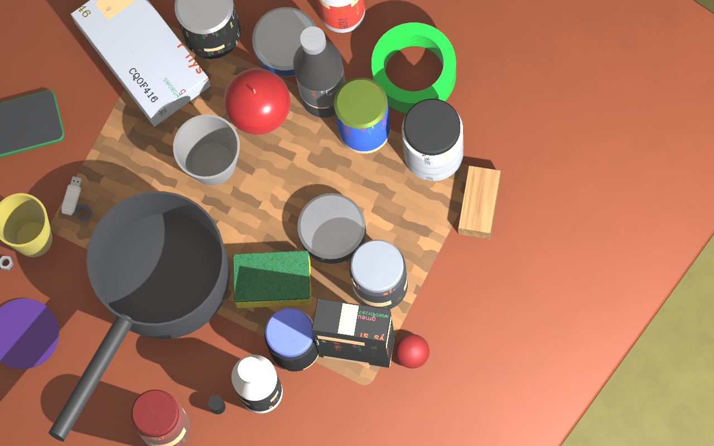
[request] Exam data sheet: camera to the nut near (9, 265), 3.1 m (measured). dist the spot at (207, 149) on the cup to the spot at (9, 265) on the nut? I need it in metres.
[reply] I get 0.29 m.
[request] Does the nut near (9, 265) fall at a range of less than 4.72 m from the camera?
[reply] yes
